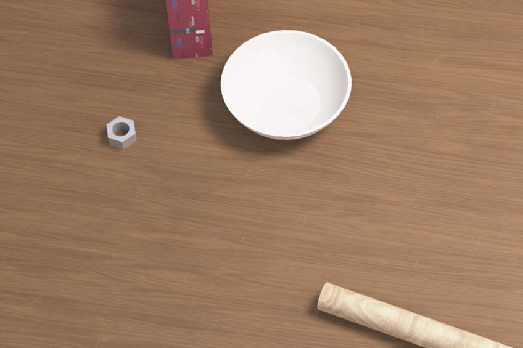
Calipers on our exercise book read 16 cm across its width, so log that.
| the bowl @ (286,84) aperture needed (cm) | 12 |
